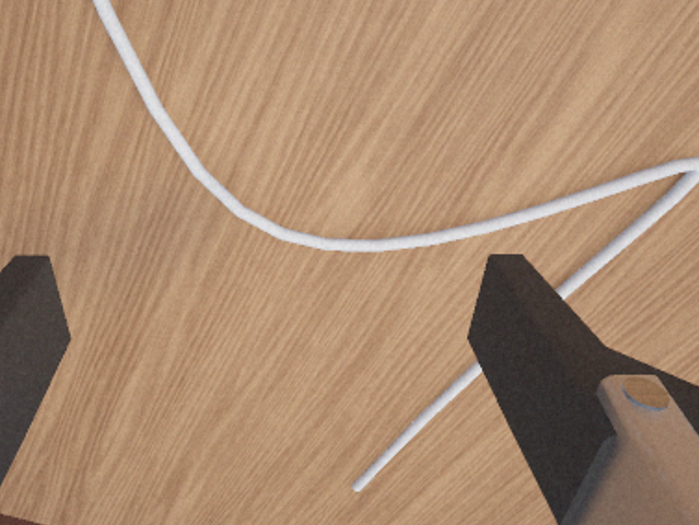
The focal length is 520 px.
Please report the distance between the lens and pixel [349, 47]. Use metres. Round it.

0.15m

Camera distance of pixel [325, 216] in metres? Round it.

0.18m

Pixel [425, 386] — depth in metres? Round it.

0.23m

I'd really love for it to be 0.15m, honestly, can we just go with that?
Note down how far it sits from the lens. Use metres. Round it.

0.23m

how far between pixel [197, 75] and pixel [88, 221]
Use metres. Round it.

0.07m

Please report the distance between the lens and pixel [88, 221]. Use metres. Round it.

0.17m

